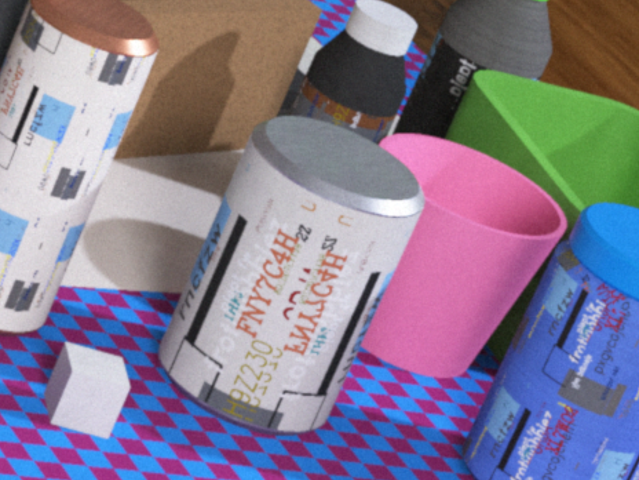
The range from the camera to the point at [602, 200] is 5.8 ft.
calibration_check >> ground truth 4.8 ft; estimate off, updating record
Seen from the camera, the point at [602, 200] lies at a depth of 4.8 ft.
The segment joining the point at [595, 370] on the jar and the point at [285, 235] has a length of 0.4 ft.
